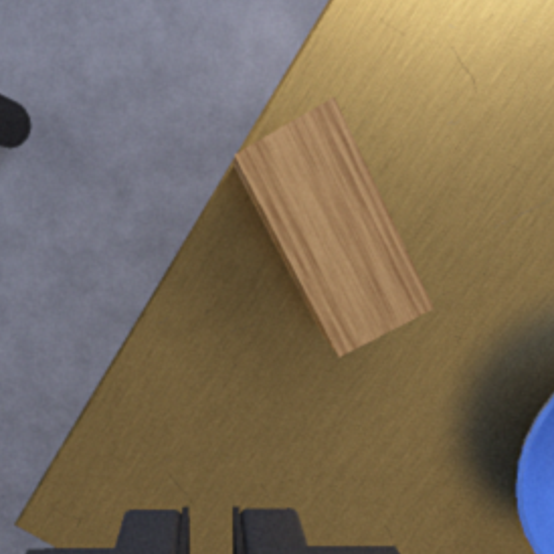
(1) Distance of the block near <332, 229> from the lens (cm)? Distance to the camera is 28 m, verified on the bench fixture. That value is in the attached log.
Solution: Roughly 28 cm. The 28 m figure must have the wrong number or unit.
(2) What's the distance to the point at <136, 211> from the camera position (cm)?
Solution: 121.7 cm
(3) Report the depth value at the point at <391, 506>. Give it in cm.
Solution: 35.2 cm
